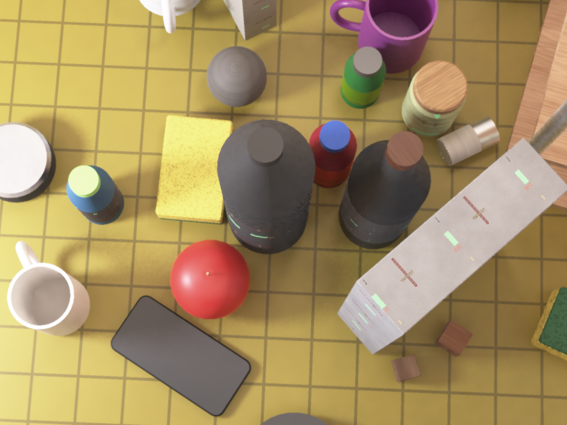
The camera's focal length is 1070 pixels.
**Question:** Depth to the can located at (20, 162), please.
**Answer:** 1.154 meters.

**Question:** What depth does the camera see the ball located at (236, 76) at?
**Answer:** 1.143 meters.

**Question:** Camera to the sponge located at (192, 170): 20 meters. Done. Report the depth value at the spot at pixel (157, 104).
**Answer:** 1.204 meters.

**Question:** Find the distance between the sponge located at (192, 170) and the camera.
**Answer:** About 1.159 meters, going by the photo. Is 20 meters a typo?

